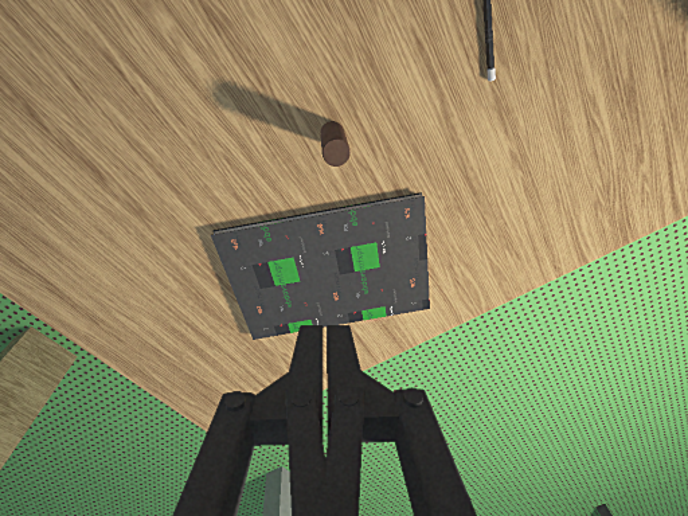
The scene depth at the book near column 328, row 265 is 0.436 m.
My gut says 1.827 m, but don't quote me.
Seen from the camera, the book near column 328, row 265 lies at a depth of 0.436 m.
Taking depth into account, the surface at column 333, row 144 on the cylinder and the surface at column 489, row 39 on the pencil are 0.166 m apart.
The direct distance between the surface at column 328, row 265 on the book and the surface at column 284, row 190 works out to 0.099 m.
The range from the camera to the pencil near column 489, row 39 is 0.33 m.
